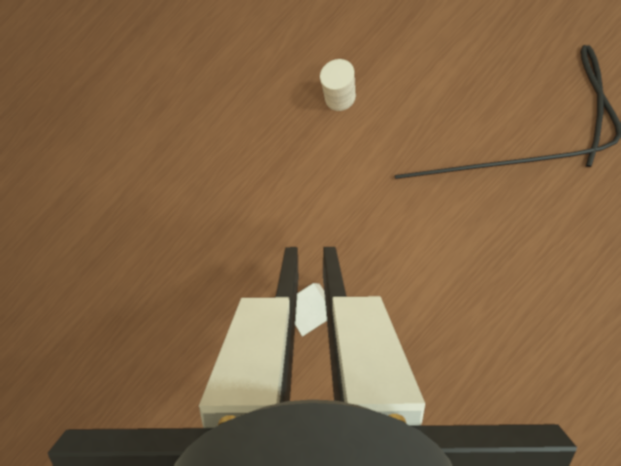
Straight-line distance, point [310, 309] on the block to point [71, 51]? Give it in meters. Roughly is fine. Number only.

0.39

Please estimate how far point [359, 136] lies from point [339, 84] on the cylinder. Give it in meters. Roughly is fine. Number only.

0.04

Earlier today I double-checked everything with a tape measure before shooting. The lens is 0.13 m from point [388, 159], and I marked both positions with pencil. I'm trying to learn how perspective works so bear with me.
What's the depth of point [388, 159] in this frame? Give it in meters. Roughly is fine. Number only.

0.13

